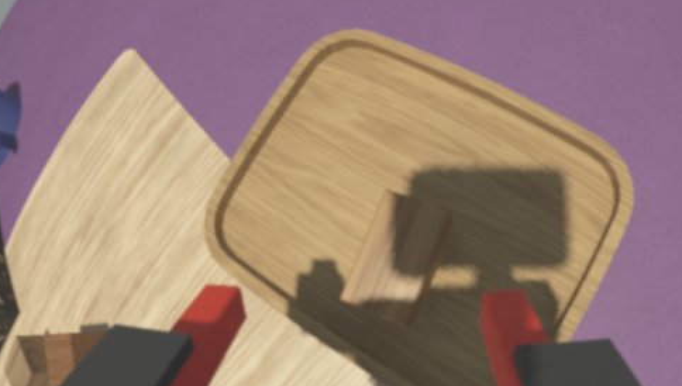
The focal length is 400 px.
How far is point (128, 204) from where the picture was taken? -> ~240 millimeters
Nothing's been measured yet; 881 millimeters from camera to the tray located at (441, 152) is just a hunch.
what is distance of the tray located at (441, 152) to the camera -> ~183 millimeters
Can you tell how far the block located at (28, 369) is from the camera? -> ~201 millimeters
